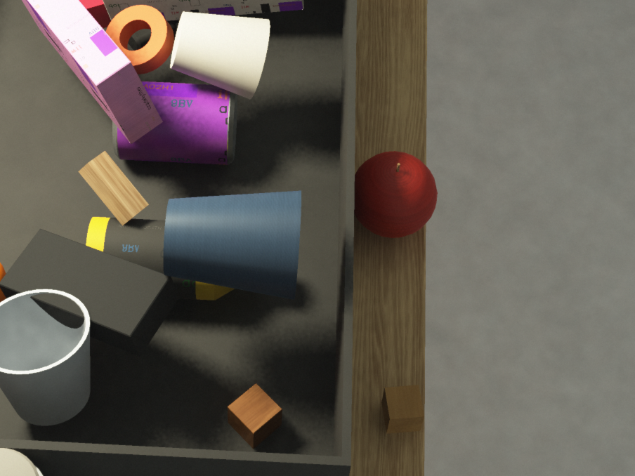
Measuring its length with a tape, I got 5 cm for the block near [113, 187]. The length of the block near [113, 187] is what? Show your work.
Real span = 5.0 cm, as given
So the length is 5.0 cm.
